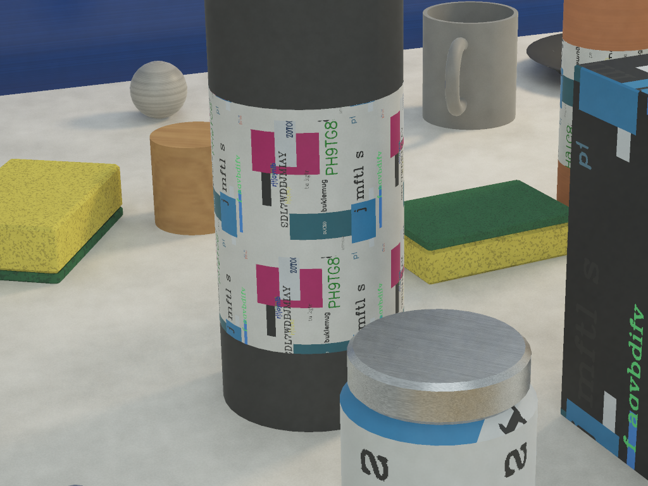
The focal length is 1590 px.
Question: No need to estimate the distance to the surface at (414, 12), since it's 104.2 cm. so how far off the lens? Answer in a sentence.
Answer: The camera is 104.2 cm from the surface at (414, 12).

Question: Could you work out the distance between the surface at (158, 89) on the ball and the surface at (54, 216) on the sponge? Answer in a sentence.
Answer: I get 20.3 cm.

